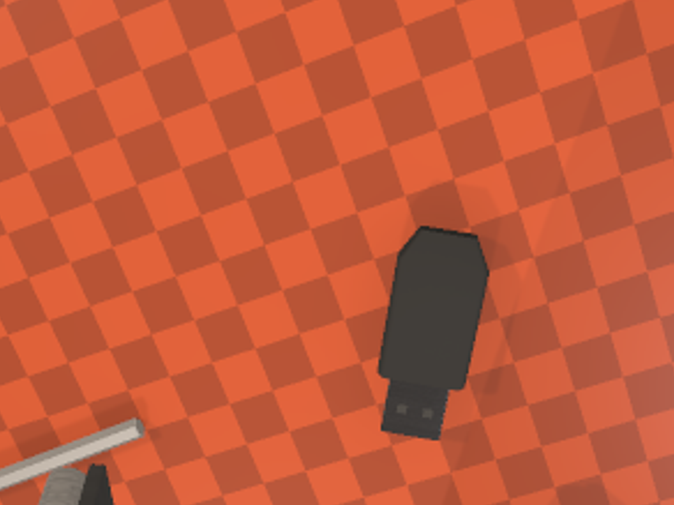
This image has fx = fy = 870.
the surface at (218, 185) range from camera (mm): 173
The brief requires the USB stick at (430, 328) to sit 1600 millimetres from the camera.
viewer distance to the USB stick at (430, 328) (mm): 168
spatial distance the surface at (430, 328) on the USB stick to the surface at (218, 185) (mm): 50
